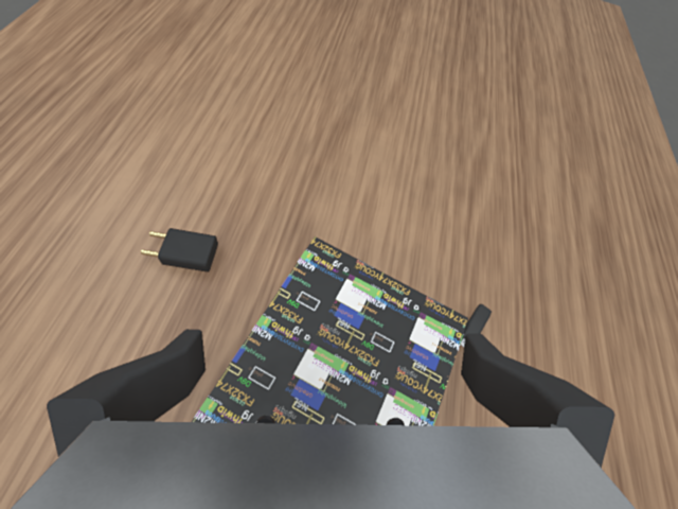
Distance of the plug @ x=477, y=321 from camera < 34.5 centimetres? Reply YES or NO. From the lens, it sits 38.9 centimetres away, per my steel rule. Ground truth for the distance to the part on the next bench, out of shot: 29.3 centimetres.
NO.
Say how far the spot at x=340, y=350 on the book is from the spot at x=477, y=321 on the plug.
16 centimetres.
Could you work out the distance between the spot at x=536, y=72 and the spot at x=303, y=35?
43.7 centimetres.
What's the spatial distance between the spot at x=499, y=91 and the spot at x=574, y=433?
63.6 centimetres.
